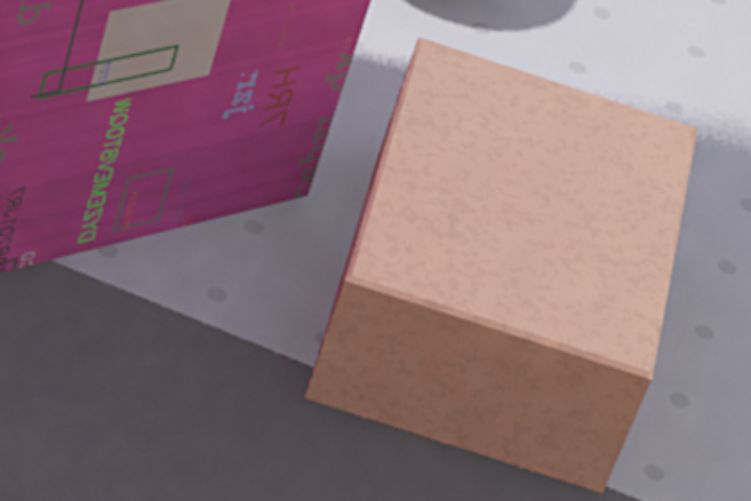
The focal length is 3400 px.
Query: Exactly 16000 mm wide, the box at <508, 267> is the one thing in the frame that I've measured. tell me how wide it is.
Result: Roughly 52 mm. The 16000 mm figure must have the wrong number or unit.
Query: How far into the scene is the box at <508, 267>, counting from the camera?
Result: 558 mm or so.
